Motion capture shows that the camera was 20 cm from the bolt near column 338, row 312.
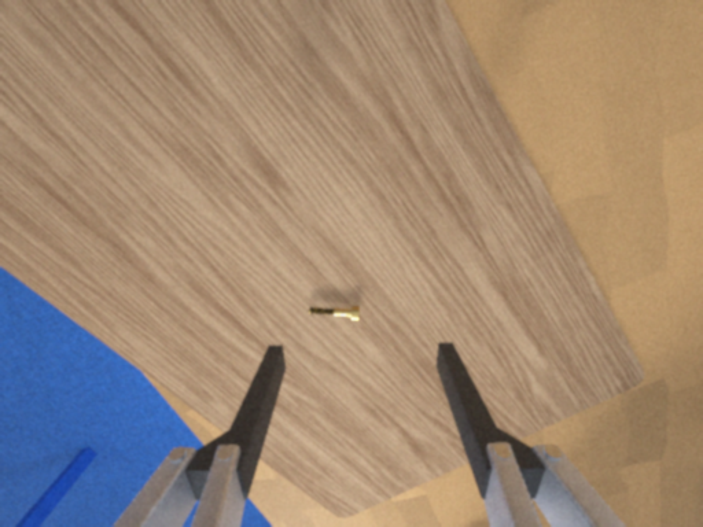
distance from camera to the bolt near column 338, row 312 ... 20 cm.
